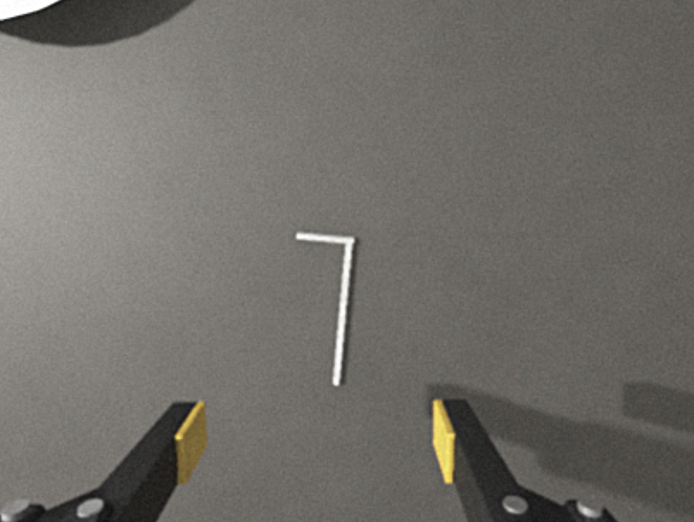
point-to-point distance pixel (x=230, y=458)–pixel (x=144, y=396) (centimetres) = 5
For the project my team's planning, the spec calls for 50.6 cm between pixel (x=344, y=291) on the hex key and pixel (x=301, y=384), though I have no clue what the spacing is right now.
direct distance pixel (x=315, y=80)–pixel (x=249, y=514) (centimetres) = 20.5
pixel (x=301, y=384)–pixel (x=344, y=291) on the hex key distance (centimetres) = 4.9
